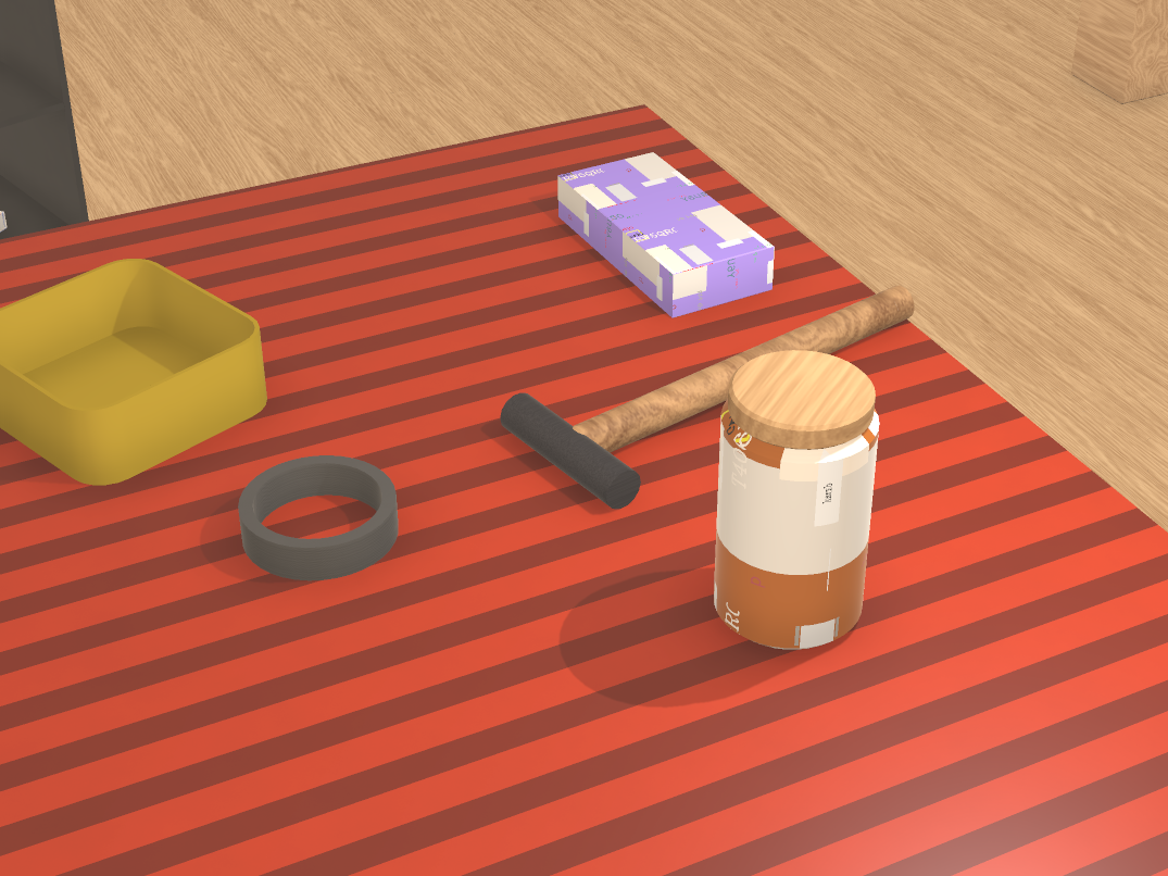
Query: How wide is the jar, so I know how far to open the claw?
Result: 8.2 centimetres
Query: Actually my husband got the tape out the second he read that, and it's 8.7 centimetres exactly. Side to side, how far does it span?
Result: 8.7 centimetres
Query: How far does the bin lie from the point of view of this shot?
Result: 142.3 centimetres
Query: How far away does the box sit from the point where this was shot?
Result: 151.5 centimetres
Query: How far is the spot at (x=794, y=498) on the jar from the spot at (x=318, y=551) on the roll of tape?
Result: 30.3 centimetres
